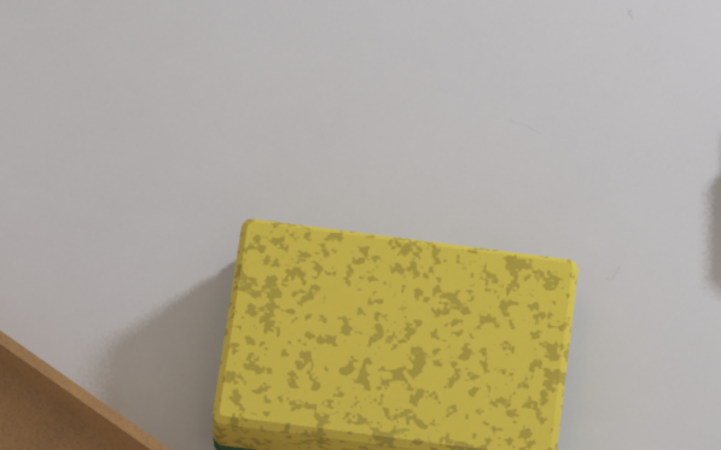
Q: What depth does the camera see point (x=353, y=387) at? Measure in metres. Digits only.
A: 1.37
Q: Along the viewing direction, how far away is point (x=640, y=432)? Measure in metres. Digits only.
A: 1.4
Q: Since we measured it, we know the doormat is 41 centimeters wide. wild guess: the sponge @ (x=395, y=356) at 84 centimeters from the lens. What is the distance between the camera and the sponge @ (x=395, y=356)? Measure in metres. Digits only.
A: 1.38
